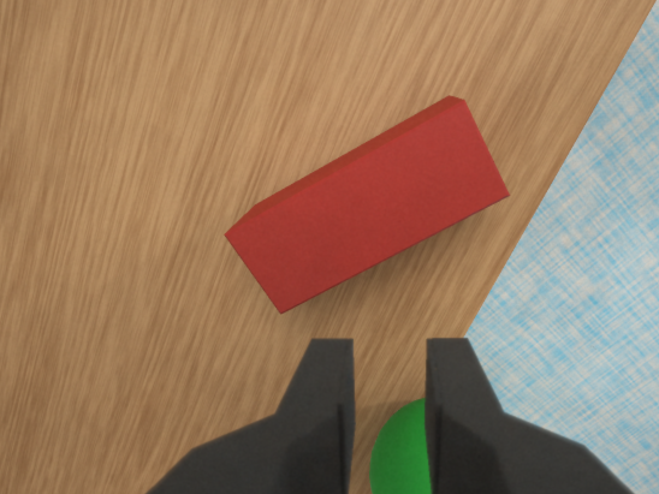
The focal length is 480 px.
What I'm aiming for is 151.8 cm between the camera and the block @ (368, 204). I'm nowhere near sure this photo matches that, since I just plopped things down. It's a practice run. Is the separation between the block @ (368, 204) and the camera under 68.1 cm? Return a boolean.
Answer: True
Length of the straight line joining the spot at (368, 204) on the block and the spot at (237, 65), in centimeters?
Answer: Roughly 7.9 cm
